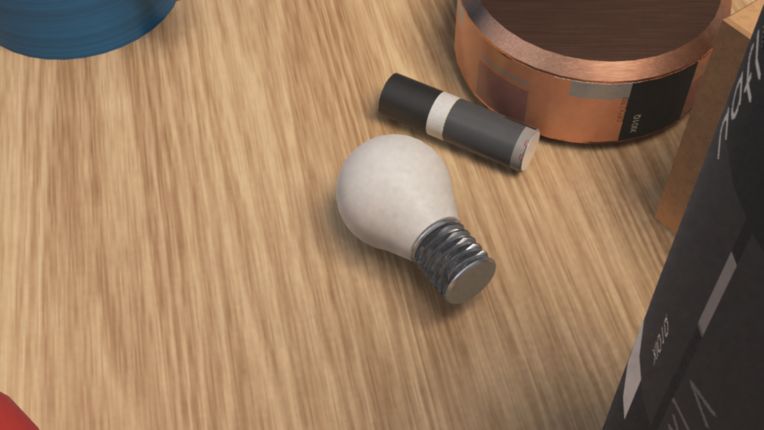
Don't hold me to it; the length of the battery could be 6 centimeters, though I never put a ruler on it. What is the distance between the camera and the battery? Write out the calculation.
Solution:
Real size ≈ 5.1 cm
Edge pixels: (381, 91), (534, 152)
Size in pixels = sqrt((534 - 381)^2 + (152 - 91)^2) = 165 px
Focal length ≈ 990 px
Depth = focal length * real size / size in pixels = 990 * 5.1 / 165 = 30.6 cm
